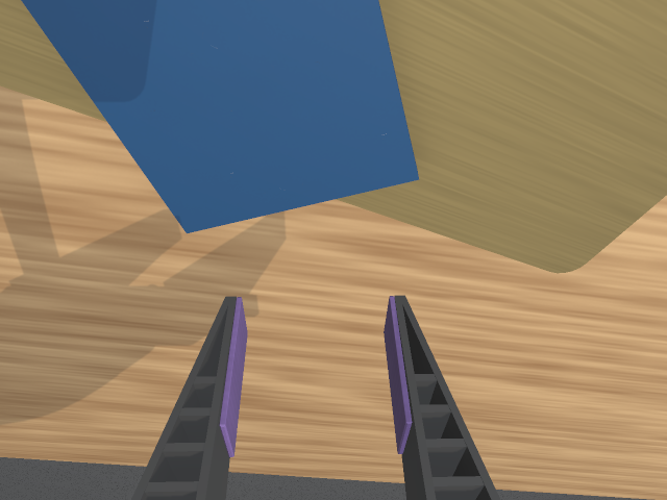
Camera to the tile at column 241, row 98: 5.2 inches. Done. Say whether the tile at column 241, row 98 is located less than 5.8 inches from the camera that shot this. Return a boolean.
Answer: True
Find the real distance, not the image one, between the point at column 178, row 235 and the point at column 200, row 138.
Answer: Straight line: 1.9 inches.
